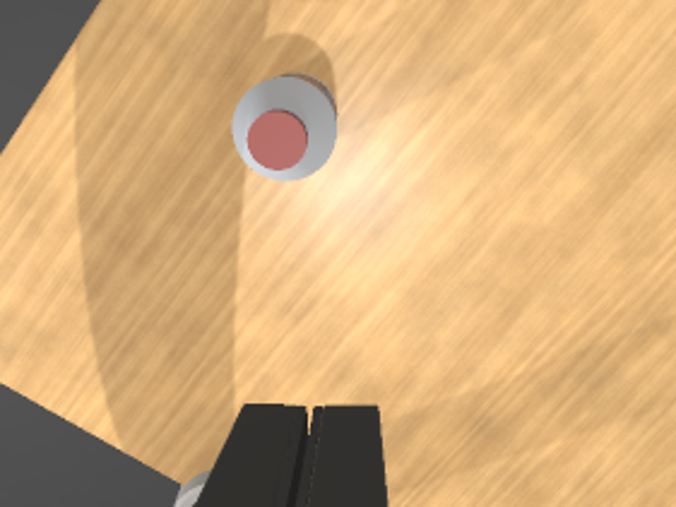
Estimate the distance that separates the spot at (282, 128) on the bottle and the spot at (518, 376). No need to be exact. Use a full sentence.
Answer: The vector from the spot at (282, 128) on the bottle to the spot at (518, 376) has a length of 13 inches.
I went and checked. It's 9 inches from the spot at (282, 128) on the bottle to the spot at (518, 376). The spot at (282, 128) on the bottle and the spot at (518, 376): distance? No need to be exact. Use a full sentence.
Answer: The Euclidean distance from the spot at (282, 128) on the bottle to the spot at (518, 376) measures 9 inches.
